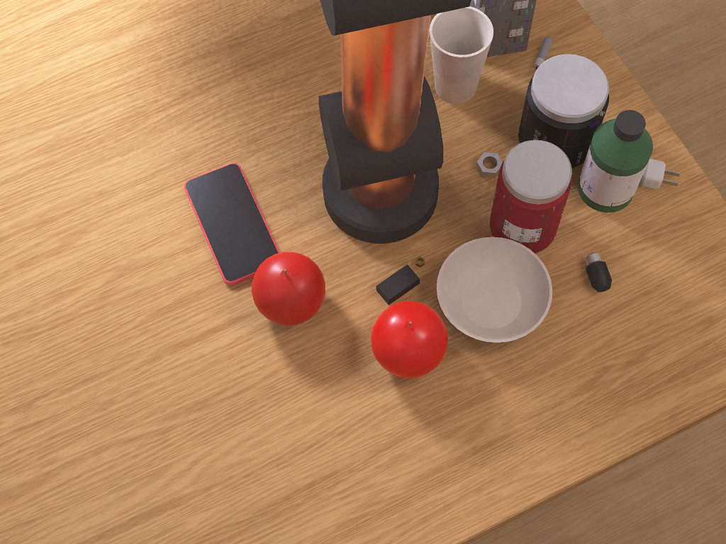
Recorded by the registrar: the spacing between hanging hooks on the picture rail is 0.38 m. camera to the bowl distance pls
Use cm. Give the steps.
Real size ≈ 12.0 cm
Opposite edges: (437, 290), (551, 290)
Size in the image = 551 − 437 = 114 px
Focal length ≈ 1070 px
Depth = focal length × real size ÷ size in the image = 1070 × 12.0 ÷ 114 = 112.6 cm
